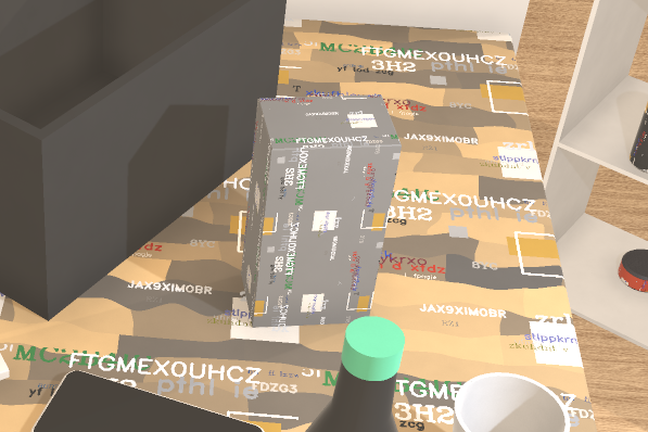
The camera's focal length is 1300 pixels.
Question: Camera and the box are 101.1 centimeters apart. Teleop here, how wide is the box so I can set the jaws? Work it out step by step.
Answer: Distance from the camera ≈ 101.1 cm (your figure)
Edges: (247, 204), (388, 217)
Size in the image = √((388 - 247)² + (217 - 204)²) = 142 px
True size = distance from the camera · size in the image / focal length = 101.1 · 142 / 1300 = 11.0 cm
